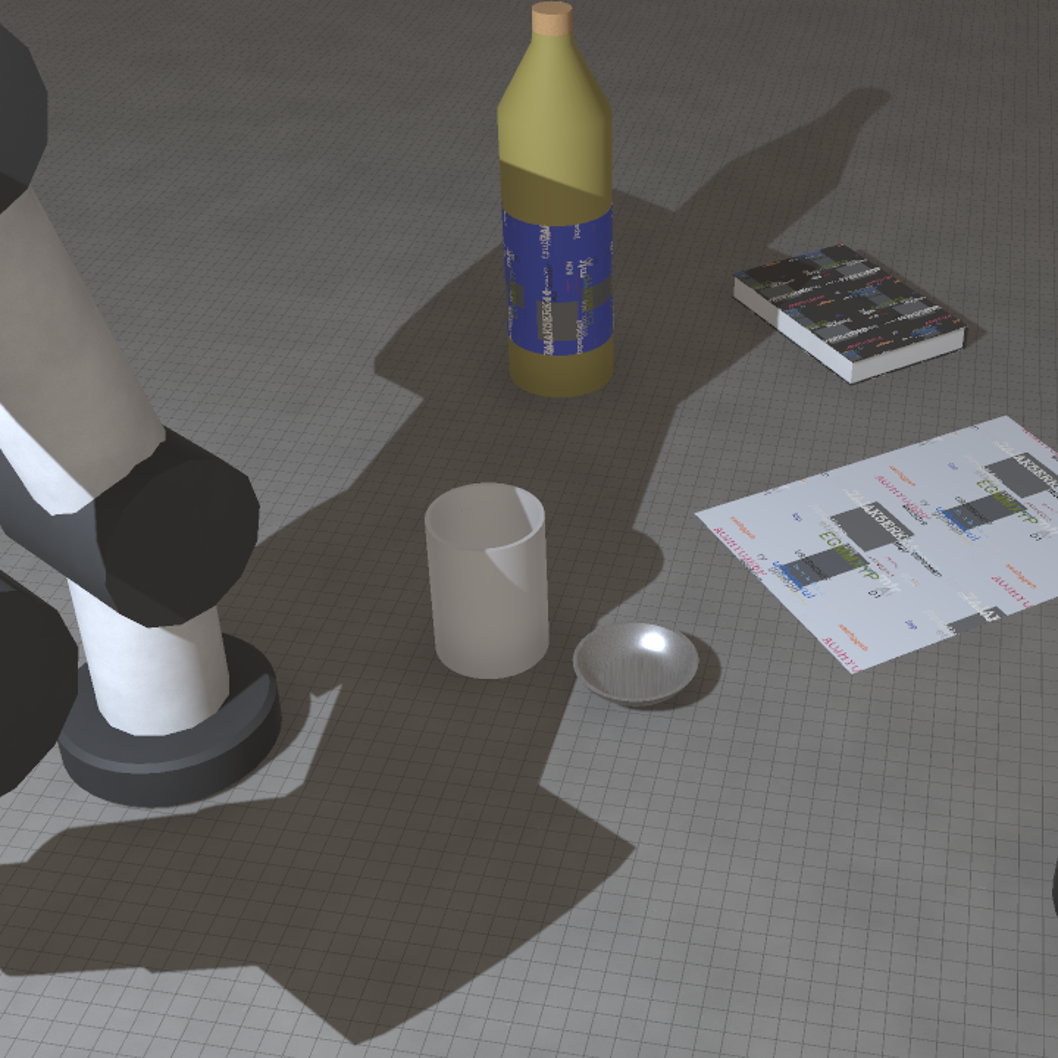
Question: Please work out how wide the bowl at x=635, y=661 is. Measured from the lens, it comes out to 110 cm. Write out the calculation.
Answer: Distance from the camera: about 110.0 cm (as stated)
Opposite edges: (573, 663), (697, 663)
Apparent size = 697 - 573 = 124 px
Focal length: about 1700 px
True size = distance from the camera * apparent size / focal length = 110.0 * 124 / 1700 = 8.0 cm
